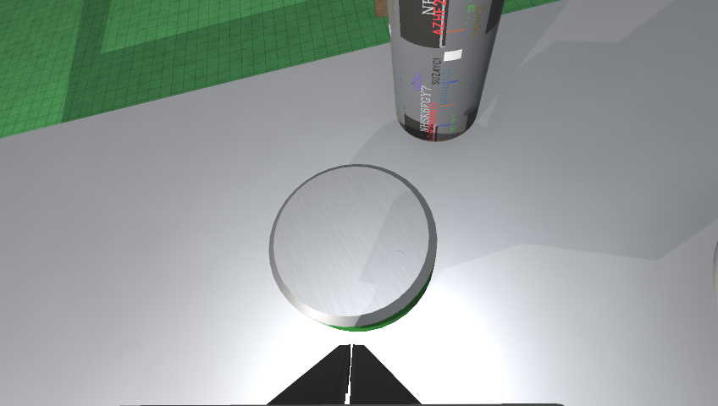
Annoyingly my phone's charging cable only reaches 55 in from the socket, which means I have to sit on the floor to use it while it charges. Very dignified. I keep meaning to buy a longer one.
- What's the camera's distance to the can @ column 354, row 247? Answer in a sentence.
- It's roughly 6.6 in from the lens.
